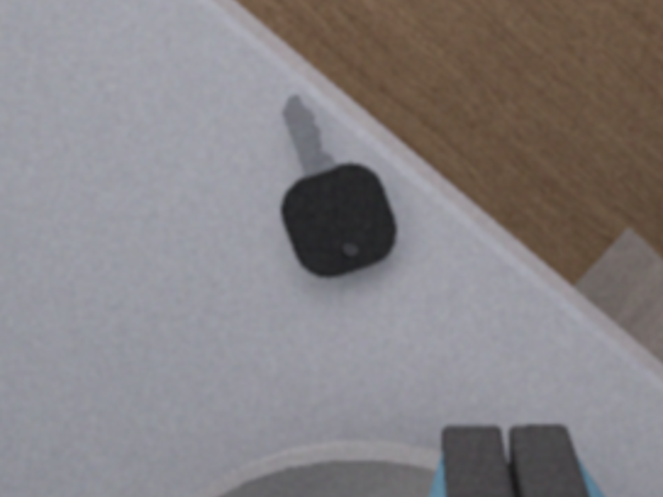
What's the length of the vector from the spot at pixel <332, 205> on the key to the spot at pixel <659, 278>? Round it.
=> about 60 centimetres
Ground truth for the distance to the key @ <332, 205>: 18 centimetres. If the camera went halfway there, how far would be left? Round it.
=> 9 centimetres
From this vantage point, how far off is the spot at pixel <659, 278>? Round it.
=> about 68 centimetres
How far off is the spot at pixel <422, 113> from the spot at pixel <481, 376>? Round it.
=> about 64 centimetres
